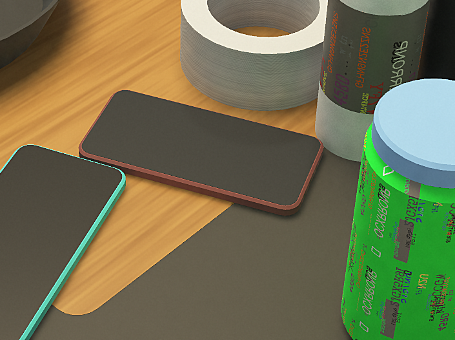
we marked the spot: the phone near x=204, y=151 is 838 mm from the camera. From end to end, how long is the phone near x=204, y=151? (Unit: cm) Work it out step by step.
Depth: about 83.8 cm (given)
Edges: (95, 121), (311, 179)
Apparent size = sqrt((311 - 95)^2 + (179 - 121)^2) = 224 px
Focal length: about 1250 px
True size = depth * apparent size / focal length = 83.8 * 224 / 1250 = 15.0 cm
